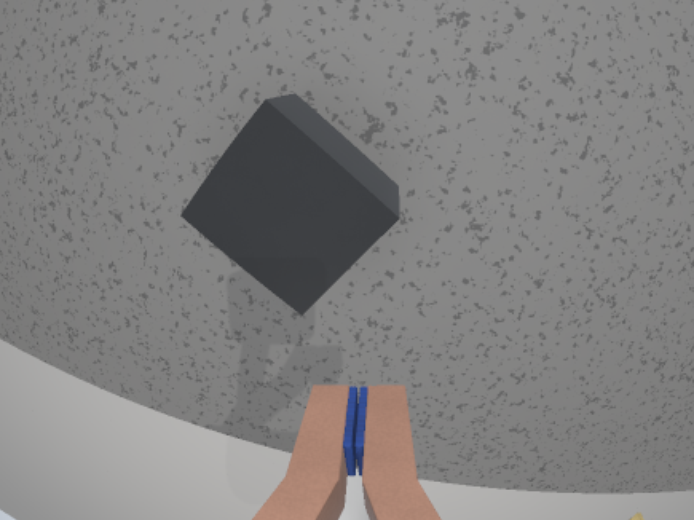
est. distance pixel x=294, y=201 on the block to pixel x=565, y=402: 21.8 cm
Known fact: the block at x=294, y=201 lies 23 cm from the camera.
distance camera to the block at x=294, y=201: 23 cm
